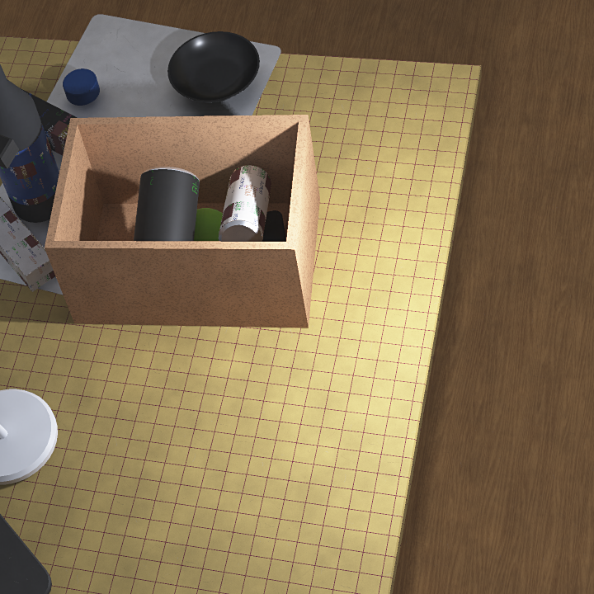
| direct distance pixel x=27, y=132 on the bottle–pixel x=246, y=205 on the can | 0.3 m |
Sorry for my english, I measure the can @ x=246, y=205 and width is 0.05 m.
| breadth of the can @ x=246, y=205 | 0.05 m |
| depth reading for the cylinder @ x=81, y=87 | 2.21 m |
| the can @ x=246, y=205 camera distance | 1.9 m |
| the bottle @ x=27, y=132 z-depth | 1.98 m |
